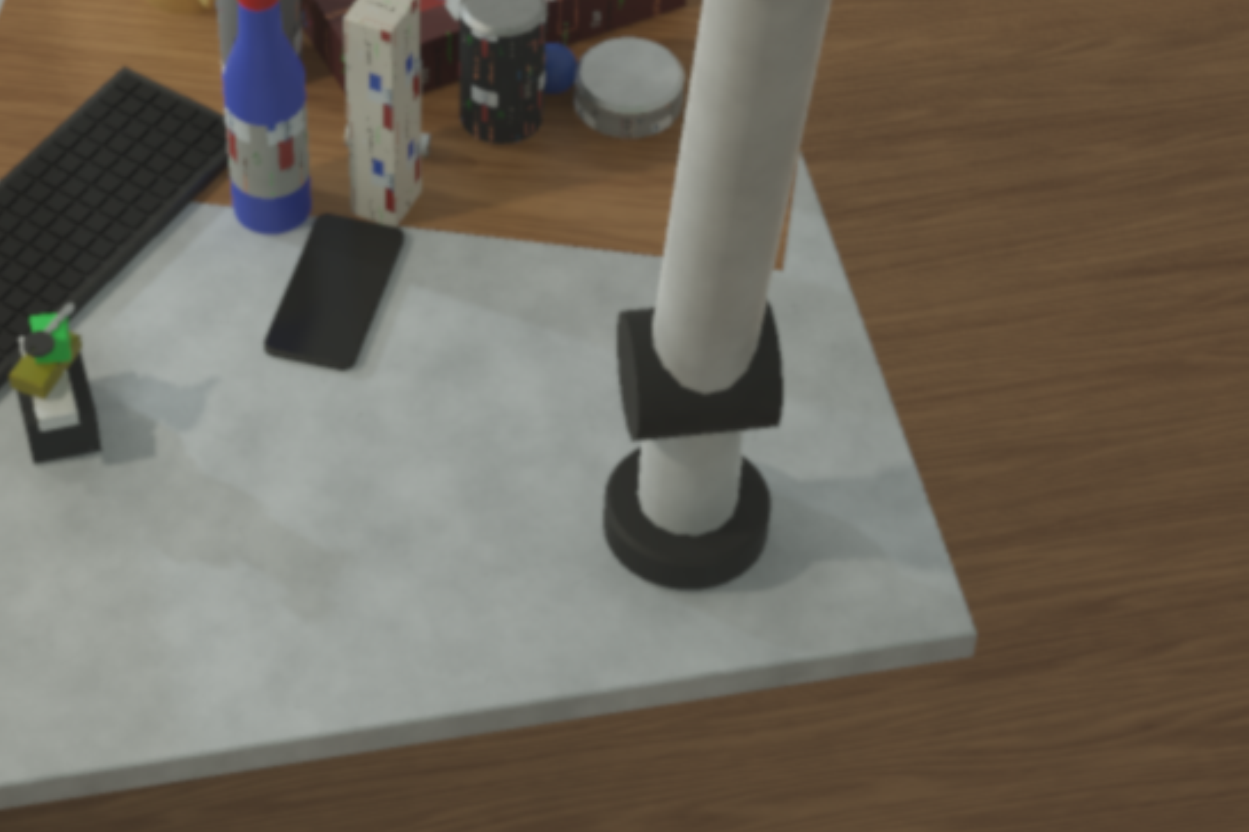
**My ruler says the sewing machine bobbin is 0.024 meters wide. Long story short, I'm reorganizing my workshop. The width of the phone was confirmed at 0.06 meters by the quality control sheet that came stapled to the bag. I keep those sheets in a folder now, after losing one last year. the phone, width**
0.06 meters.

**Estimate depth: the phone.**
About 2.01 meters.

